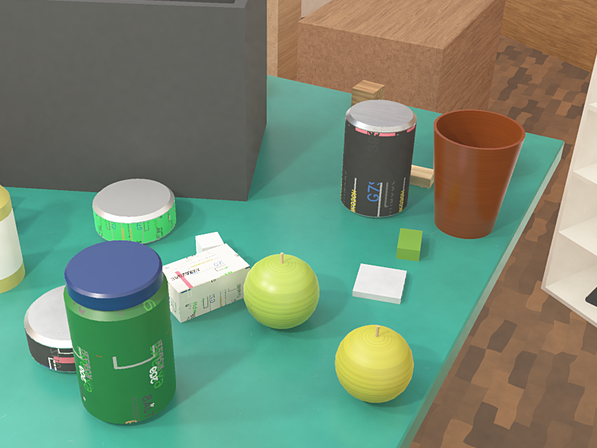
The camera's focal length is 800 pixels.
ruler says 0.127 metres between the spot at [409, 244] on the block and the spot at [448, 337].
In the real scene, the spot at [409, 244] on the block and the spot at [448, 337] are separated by 0.127 metres, point to point.
